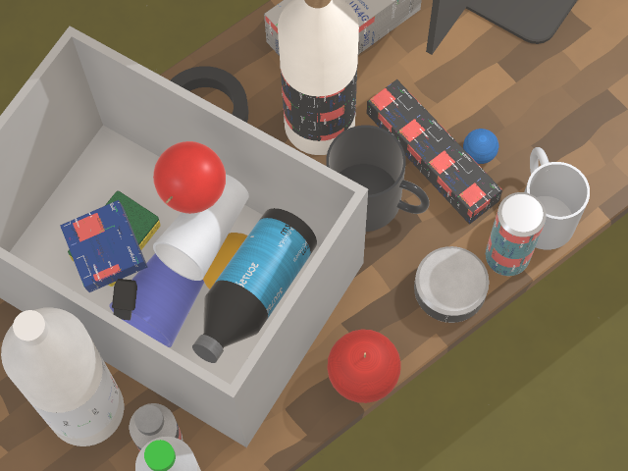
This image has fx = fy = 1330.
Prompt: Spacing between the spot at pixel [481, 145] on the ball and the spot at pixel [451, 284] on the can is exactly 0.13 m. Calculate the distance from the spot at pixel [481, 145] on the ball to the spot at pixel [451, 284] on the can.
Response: 0.13 m.

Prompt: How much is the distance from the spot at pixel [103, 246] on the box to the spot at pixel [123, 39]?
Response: 0.72 m.

